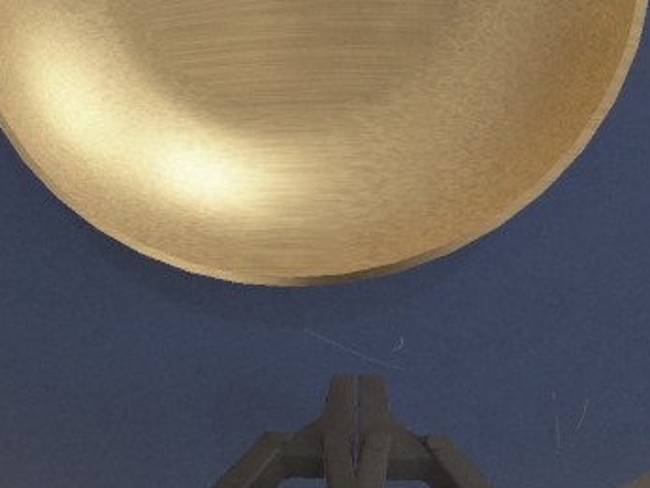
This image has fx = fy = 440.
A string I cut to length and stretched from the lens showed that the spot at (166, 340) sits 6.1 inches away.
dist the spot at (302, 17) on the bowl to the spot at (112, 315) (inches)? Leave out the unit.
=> 4.8
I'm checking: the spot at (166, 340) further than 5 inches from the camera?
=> yes
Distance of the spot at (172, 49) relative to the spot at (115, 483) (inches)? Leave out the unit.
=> 11.1
